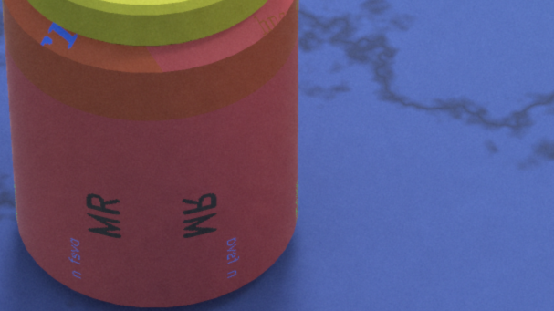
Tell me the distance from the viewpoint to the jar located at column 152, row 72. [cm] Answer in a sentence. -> The depth of the jar located at column 152, row 72 is 104 centimeters.
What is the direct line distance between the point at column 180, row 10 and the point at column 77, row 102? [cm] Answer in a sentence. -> The distance from the point at column 180, row 10 to the point at column 77, row 102 is 4.5 centimeters.
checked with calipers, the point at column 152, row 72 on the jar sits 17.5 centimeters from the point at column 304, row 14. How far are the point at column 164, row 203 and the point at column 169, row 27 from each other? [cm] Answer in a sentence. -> The straight-line distance between the point at column 164, row 203 and the point at column 169, row 27 is 6.3 centimeters.
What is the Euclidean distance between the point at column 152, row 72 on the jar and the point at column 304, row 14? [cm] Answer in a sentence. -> Going straight from the point at column 152, row 72 on the jar to the point at column 304, row 14 covers 17.5 centimeters.
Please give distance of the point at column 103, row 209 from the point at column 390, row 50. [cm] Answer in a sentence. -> The Euclidean distance from the point at column 103, row 209 to the point at column 390, row 50 measures 15.3 centimeters.
